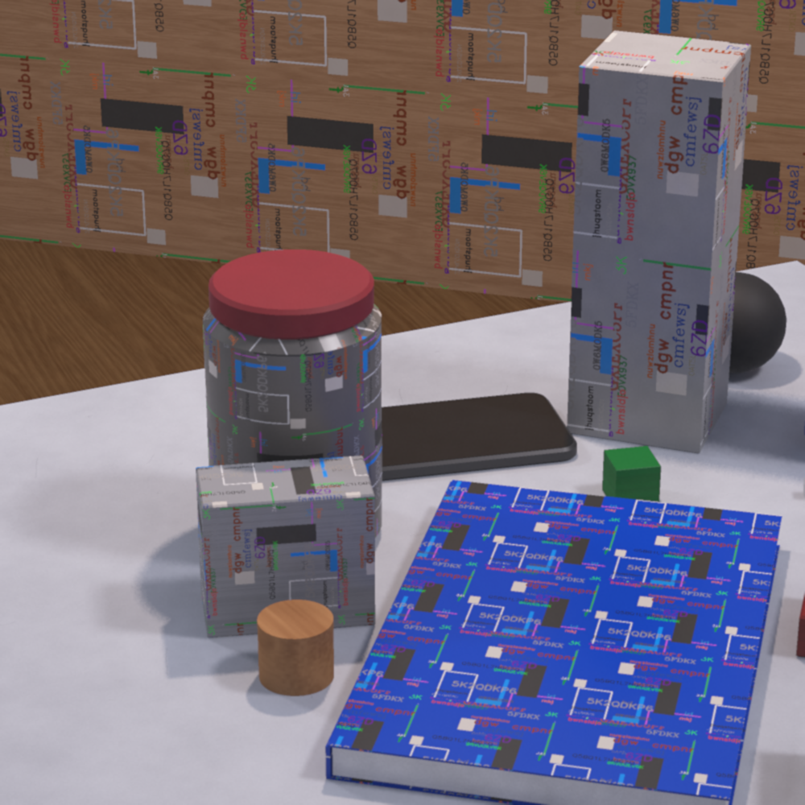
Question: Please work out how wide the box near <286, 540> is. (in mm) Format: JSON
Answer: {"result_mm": 78}

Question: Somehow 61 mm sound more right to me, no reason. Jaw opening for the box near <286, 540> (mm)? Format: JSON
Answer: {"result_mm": 78}

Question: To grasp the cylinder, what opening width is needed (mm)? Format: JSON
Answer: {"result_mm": 32}

